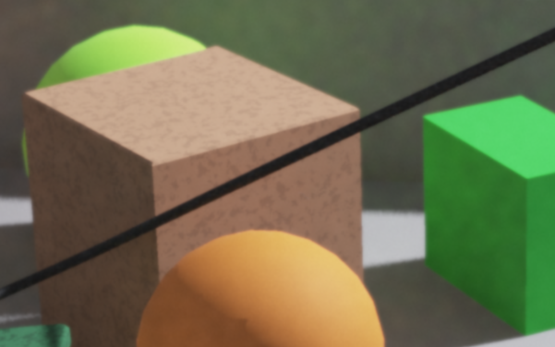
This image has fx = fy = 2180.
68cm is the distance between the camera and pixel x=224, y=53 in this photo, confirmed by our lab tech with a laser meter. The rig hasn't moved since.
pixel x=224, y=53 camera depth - 68cm
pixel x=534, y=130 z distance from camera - 69.3cm
